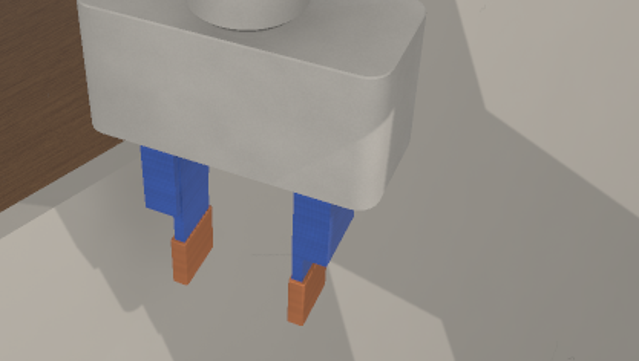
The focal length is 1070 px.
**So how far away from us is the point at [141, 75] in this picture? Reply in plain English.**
The scene depth at the point at [141, 75] is 37.4 centimeters.

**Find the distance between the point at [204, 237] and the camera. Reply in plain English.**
The camera is separated from the point at [204, 237] by 46.7 centimeters.

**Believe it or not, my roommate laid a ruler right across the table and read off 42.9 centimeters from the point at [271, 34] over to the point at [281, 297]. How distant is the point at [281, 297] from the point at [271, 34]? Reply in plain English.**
The 3D distance between the point at [271, 34] and the point at [281, 297] comes to 42.9 centimeters.

